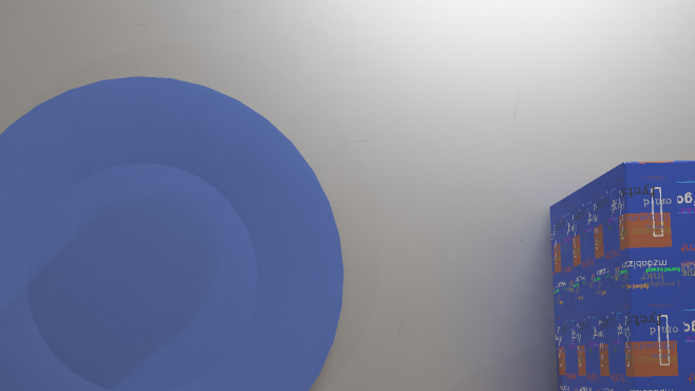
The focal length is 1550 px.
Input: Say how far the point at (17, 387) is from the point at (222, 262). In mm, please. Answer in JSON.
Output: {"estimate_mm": 147}
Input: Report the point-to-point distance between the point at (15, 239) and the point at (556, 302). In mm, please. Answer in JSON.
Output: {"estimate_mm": 337}
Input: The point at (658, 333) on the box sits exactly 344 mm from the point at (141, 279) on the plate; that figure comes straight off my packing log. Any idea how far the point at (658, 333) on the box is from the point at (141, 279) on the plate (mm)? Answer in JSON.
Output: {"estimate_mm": 344}
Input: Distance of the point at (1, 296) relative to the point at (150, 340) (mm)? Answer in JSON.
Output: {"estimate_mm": 96}
